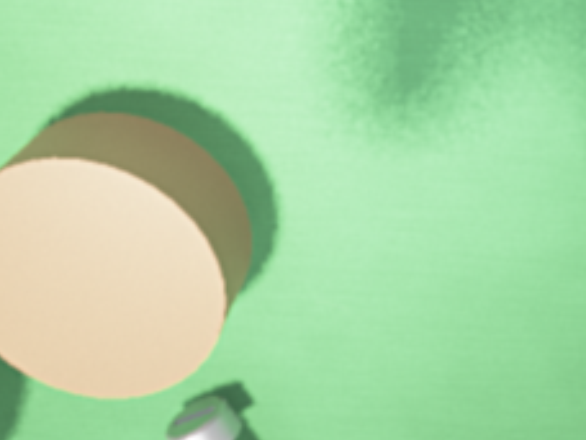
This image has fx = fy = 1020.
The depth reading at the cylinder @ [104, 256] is 0.199 m.
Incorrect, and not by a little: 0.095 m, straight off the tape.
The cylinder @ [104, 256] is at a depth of 0.095 m.
